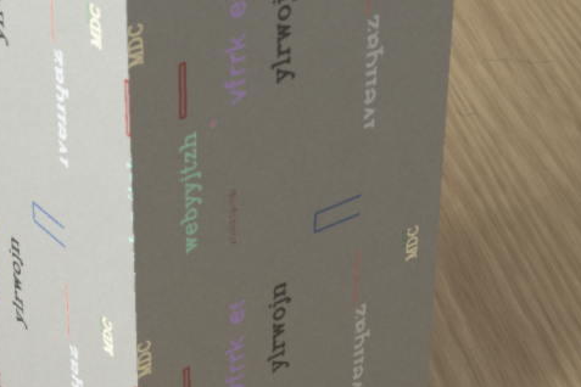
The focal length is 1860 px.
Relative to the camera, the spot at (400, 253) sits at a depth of 0.35m.
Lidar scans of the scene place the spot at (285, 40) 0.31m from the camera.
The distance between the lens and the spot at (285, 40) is 0.31m.
